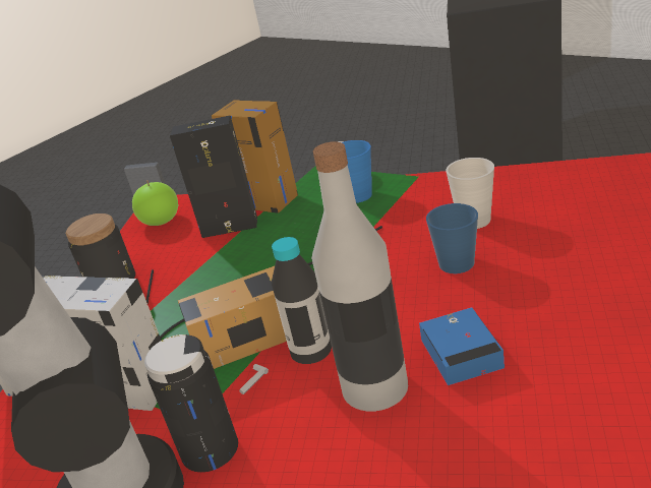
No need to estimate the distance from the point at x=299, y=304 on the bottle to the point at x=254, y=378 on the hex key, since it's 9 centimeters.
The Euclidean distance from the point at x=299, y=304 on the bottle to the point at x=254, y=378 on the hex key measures 9 centimeters.
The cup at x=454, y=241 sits 75 centimeters from the camera.
